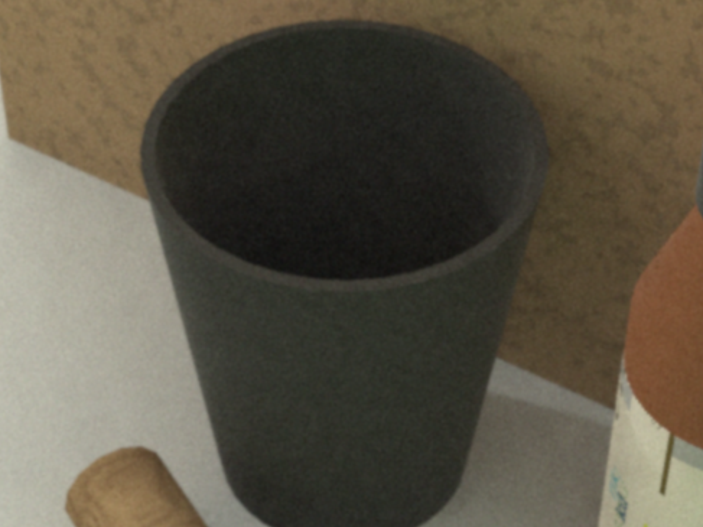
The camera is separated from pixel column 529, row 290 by 50.2 cm.
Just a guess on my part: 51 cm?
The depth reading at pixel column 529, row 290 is 50.2 cm.
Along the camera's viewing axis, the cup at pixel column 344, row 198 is 49.1 cm out.
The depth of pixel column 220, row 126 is 46.4 cm.
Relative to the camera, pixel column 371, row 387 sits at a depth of 43.1 cm.
